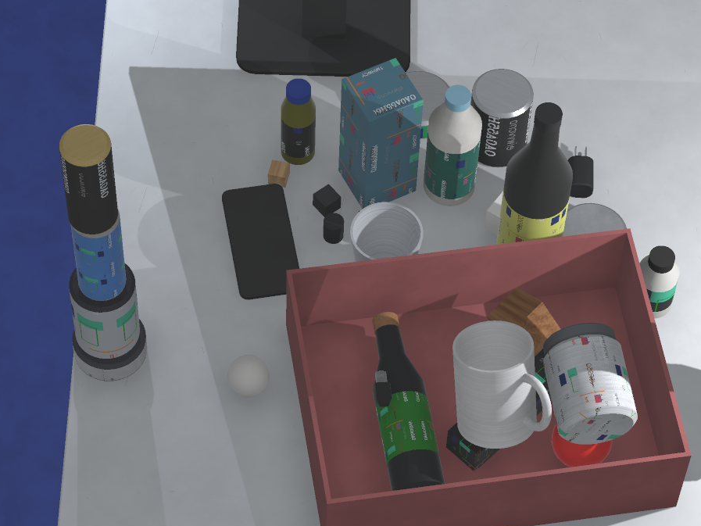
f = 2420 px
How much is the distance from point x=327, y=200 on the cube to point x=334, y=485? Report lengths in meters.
Just about 0.38 metres.
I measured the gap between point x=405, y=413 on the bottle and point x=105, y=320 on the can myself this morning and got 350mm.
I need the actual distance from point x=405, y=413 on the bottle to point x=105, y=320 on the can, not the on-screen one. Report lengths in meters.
I get 0.35 metres.
